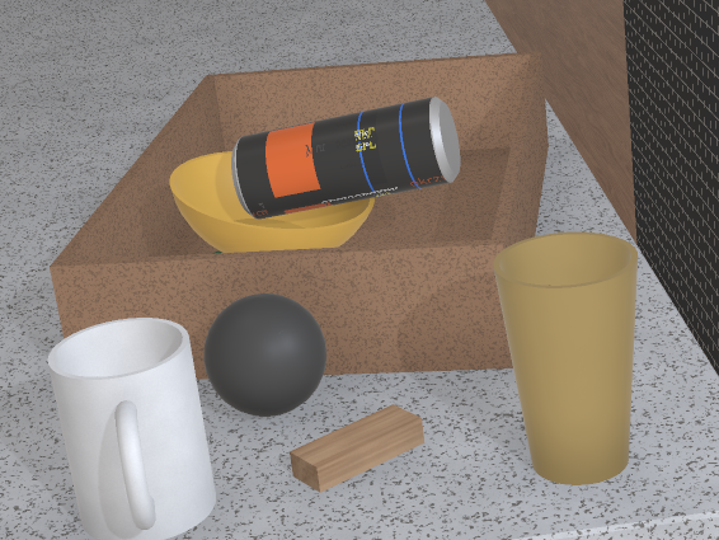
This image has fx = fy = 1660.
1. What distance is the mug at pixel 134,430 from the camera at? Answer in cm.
74.9
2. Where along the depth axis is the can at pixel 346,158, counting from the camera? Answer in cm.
99.6
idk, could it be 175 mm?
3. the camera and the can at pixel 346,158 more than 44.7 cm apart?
yes
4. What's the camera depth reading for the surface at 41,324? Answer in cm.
106.3
